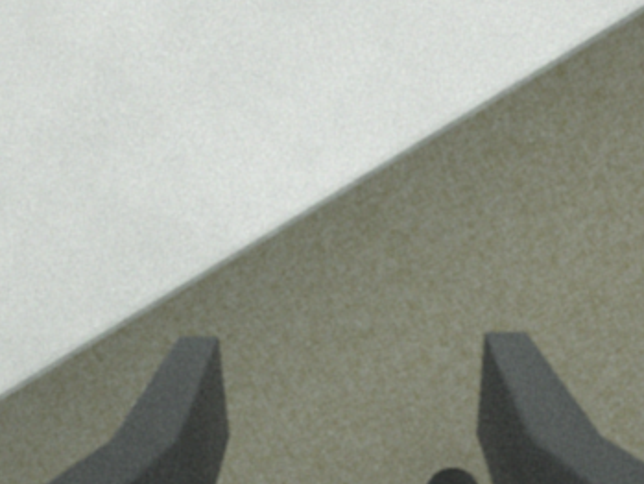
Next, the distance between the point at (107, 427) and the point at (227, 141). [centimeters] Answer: 93.2 centimeters
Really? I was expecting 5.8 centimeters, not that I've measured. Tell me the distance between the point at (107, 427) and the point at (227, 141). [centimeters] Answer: 93.2 centimeters
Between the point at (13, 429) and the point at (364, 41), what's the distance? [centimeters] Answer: 105.1 centimeters
